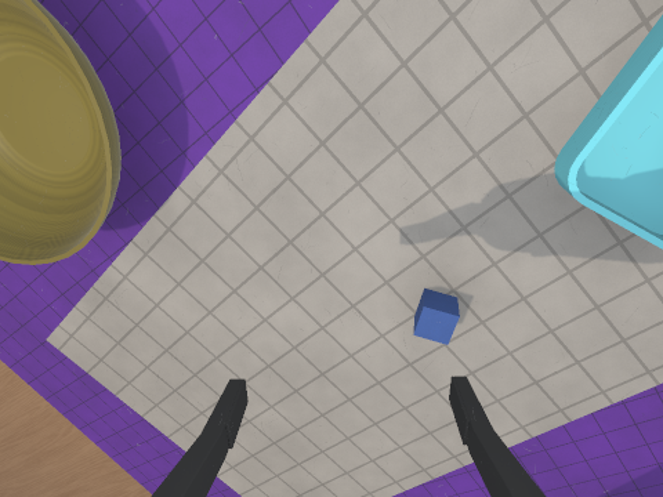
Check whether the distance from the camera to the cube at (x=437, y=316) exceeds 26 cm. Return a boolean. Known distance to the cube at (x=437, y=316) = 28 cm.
true
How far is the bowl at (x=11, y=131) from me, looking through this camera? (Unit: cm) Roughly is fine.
approximately 33 cm
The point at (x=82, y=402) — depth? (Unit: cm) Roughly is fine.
approximately 46 cm
